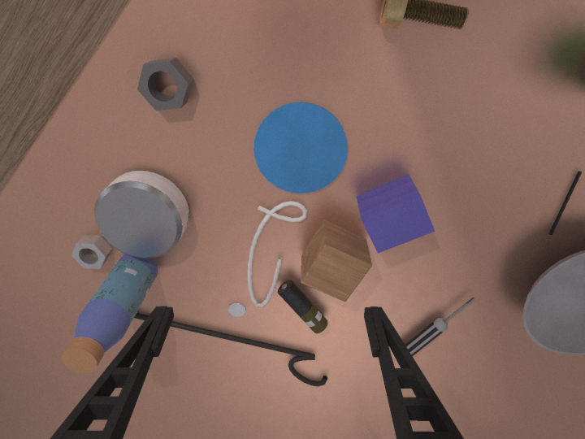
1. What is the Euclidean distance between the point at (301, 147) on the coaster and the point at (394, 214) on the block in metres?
0.105 meters
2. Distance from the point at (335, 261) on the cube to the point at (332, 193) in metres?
0.069 meters
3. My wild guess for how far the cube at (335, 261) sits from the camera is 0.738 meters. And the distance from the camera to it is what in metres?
0.385 meters
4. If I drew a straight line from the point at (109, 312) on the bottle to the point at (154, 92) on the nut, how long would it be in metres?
0.201 meters
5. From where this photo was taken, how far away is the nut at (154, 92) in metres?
0.354 meters
